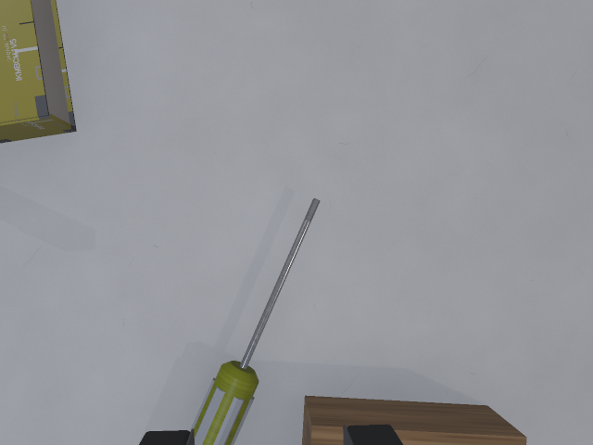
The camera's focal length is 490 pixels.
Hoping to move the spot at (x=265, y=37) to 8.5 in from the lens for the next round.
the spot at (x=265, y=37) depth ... 8.6 in
